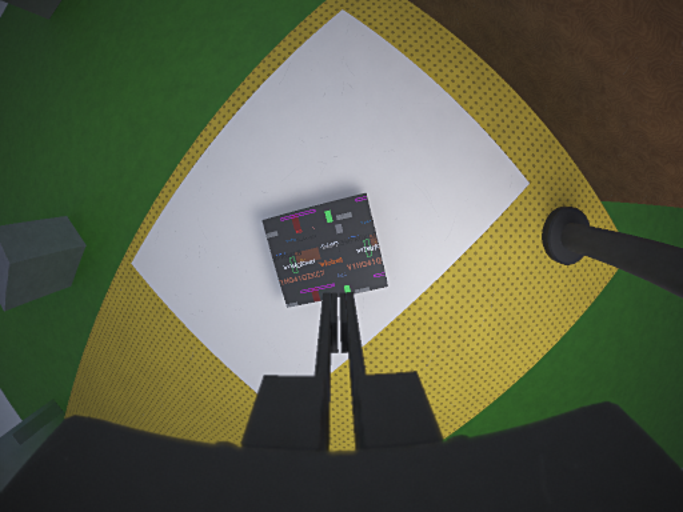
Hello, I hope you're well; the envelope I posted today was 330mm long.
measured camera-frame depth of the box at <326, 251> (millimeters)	400
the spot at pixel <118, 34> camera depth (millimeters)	1084
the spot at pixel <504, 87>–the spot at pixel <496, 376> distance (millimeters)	463
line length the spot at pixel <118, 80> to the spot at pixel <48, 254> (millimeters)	953
